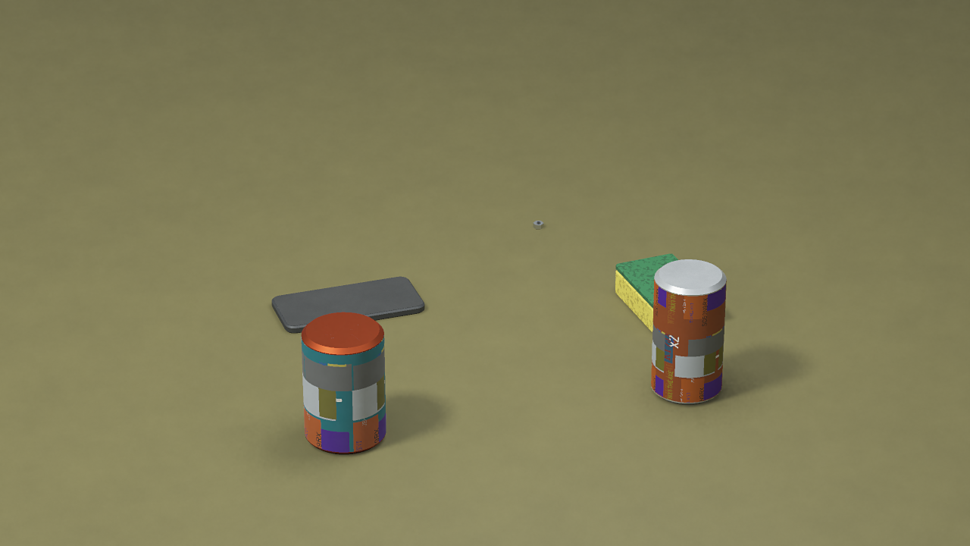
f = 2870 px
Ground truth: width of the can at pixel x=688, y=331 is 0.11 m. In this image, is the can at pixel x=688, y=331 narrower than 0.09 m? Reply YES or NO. NO
